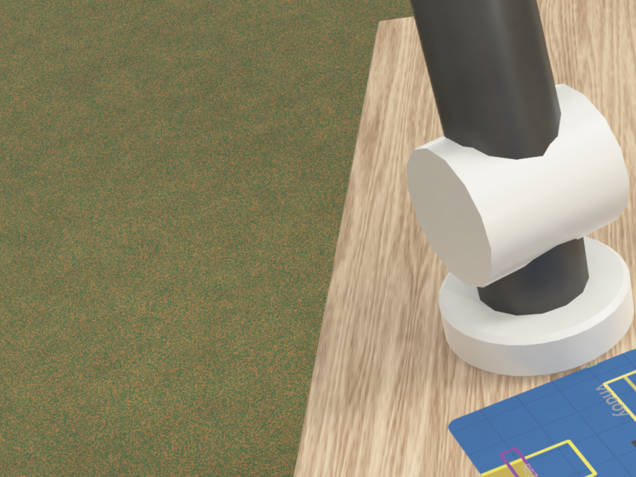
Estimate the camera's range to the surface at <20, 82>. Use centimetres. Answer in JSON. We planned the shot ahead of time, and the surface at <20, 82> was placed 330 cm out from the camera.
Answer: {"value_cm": 330}
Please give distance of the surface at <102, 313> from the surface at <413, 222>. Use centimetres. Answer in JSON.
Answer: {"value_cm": 123.7}
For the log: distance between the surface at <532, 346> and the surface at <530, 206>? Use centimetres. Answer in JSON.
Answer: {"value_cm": 10.5}
